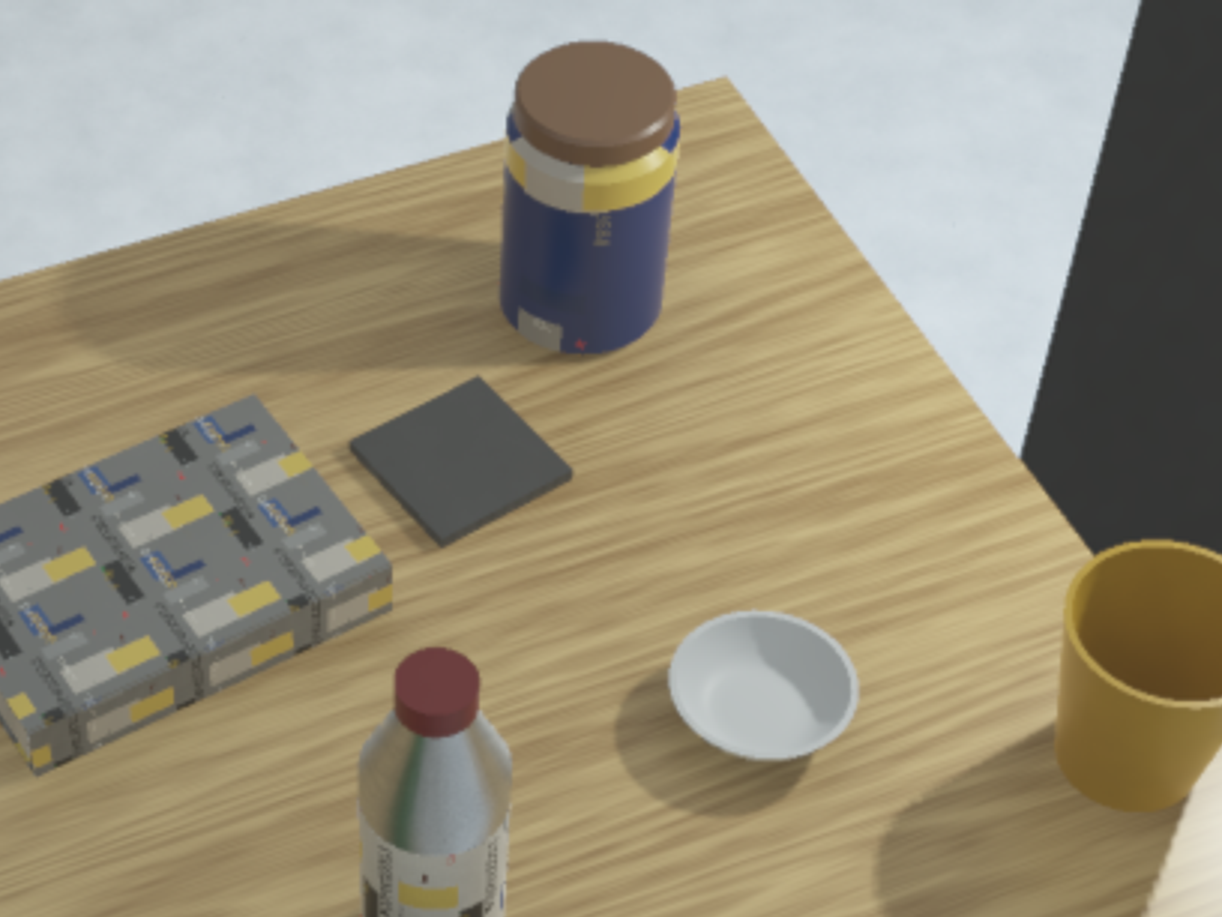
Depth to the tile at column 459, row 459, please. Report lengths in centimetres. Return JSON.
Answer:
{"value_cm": 120.6}
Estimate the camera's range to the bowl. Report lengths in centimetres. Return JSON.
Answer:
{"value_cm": 113}
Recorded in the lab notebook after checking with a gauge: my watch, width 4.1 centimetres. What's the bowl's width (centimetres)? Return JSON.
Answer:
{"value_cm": 7.6}
